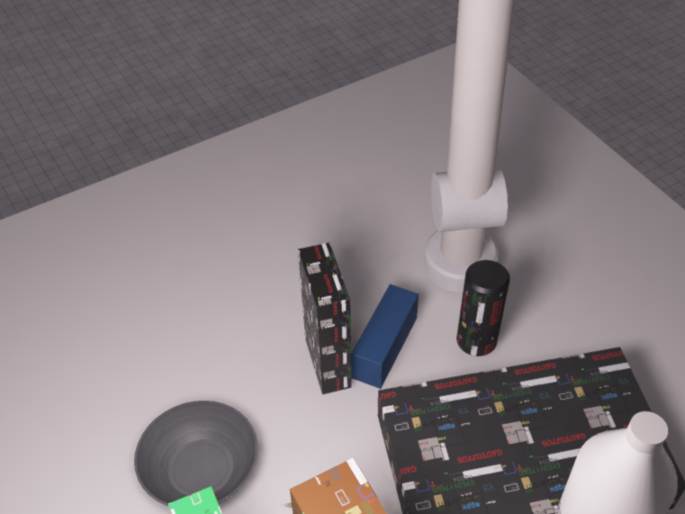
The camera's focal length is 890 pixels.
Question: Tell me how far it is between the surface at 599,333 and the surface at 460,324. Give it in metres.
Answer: 0.195 m.

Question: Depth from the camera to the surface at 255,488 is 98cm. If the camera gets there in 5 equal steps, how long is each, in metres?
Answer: 0.196 m.

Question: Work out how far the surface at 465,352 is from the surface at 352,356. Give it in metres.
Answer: 0.151 m.

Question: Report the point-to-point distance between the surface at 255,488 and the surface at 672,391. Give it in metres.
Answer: 0.512 m.

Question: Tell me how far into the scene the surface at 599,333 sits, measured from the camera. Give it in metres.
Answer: 1.112 m.

